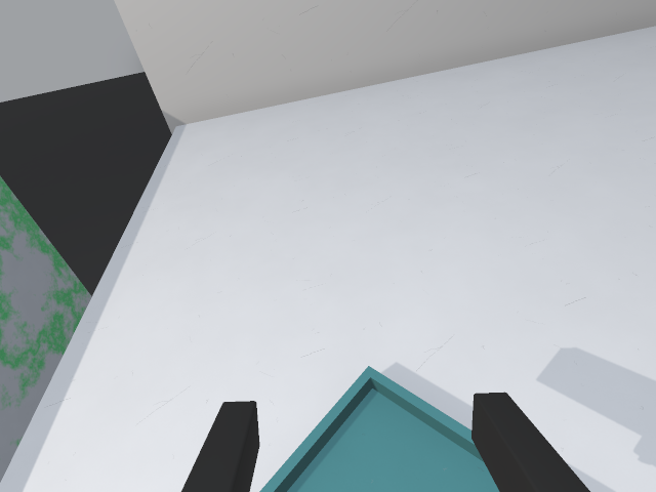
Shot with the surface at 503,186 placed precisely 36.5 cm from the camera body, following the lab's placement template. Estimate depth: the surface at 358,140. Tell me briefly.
48.7 cm.
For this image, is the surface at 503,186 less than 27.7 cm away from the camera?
No.
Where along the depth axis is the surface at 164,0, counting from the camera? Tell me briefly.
That's 53.6 cm.
